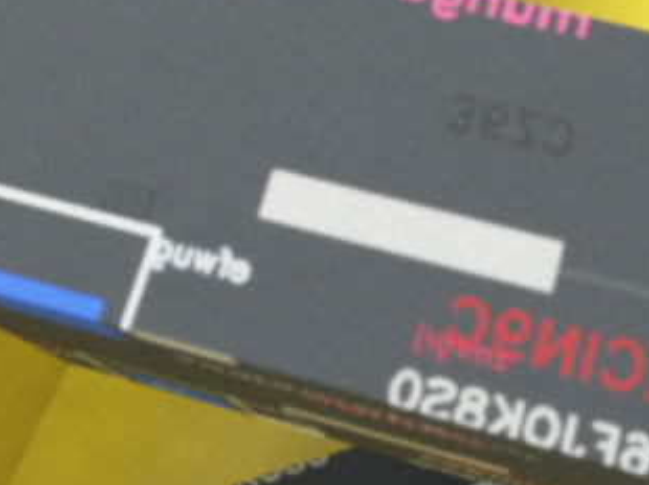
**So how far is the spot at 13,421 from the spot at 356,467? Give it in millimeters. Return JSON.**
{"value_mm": 111}

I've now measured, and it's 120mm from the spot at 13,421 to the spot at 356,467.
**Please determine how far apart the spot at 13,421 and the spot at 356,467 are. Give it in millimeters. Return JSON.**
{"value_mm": 120}

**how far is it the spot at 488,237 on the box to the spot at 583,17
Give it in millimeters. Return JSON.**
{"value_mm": 39}

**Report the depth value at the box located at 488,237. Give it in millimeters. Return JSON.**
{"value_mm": 186}

